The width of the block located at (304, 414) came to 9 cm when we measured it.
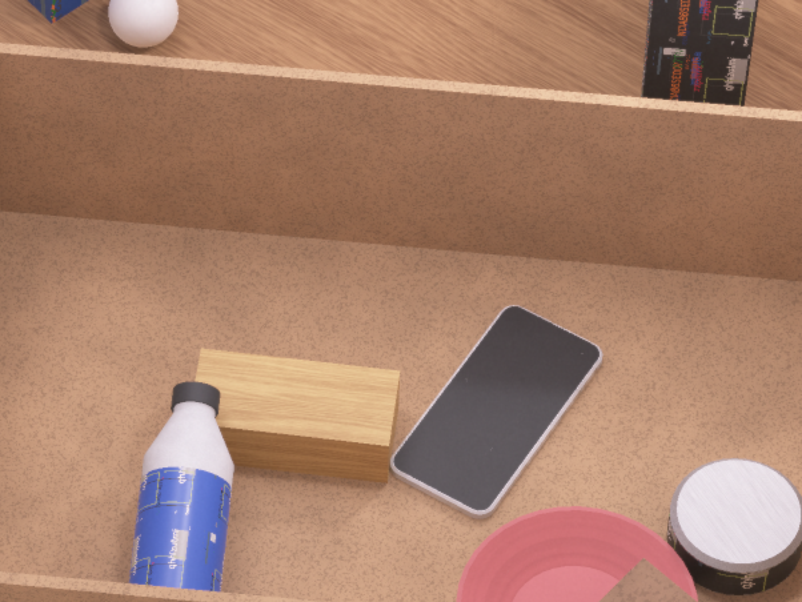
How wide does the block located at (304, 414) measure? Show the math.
Physical size ≈ 9.0 cm, as given
No estimate is needed, so the answer is 9.0 cm.
